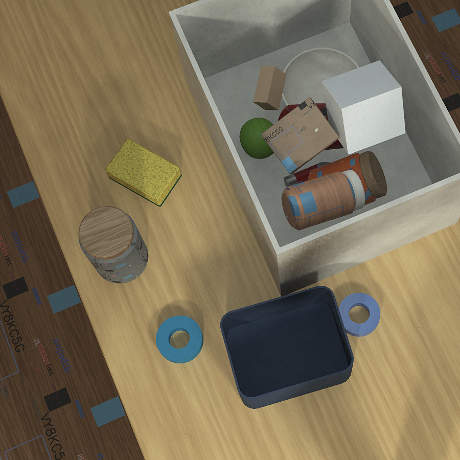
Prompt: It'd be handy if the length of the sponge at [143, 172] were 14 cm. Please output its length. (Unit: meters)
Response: 0.1 m.

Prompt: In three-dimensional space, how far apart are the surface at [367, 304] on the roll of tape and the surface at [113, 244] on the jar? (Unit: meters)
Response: 0.39 m.

